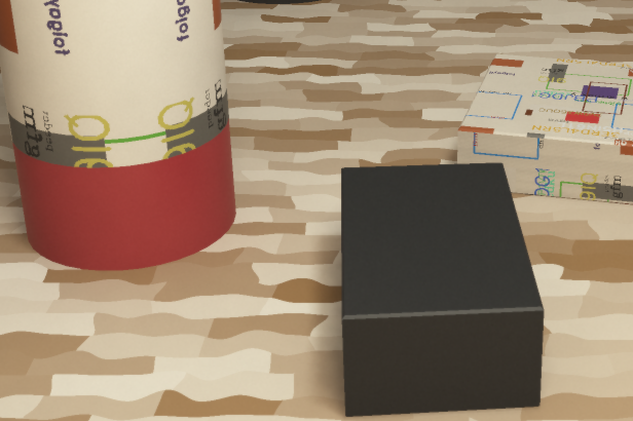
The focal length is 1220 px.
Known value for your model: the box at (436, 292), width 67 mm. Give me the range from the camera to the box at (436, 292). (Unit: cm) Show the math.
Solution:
Physical size = 6.7 cm (given)
Endpoints: (341, 292), (537, 285)
Size in the image = √((537 - 341)² + (292 - 285)²) = 196 px
Distance from the camera = focal length · physical size / size in the image = 1220 · 6.7 / 196 = 41.7 cm
